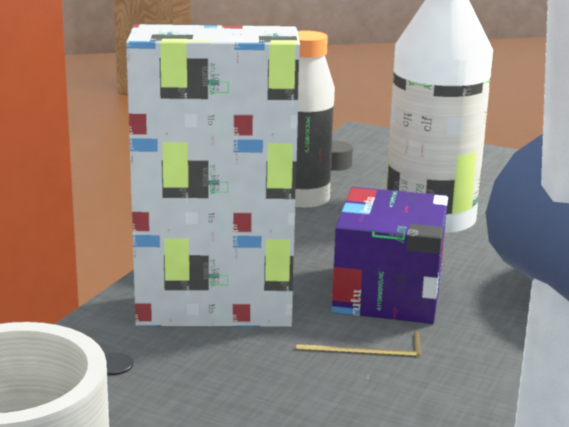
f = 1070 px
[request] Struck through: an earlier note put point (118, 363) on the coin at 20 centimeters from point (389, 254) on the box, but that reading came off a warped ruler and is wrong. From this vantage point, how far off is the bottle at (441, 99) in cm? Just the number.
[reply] 75.6
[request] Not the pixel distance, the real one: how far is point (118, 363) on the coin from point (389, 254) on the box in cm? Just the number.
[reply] 17.5
